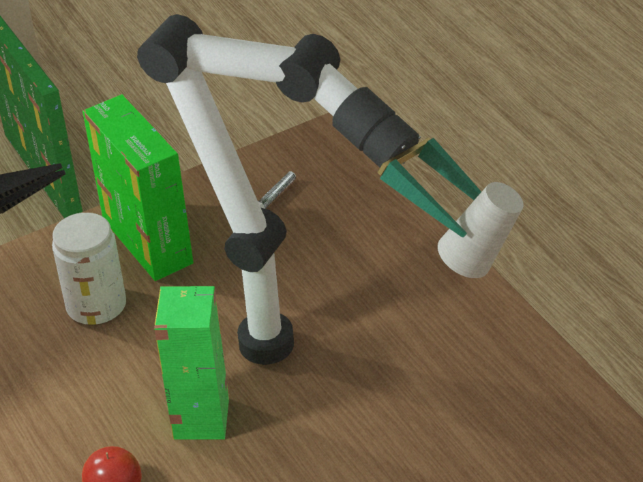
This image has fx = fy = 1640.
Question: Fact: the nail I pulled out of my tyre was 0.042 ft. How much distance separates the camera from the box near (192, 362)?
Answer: That's 6.7 ft.

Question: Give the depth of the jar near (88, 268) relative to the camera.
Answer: 7.3 ft.

